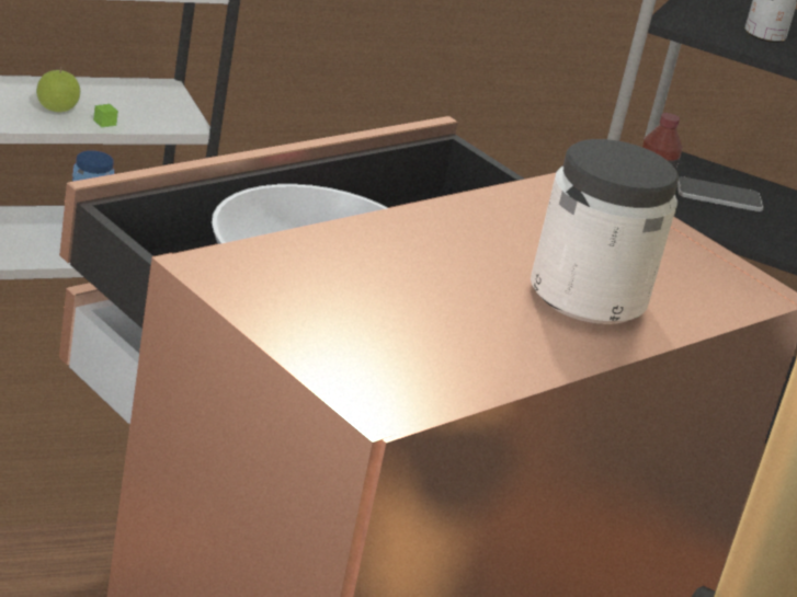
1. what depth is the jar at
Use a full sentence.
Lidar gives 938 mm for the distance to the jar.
Measured from the camera, the jar is 938 mm away.
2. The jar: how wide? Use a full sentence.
For the jar, the width is 64 mm.
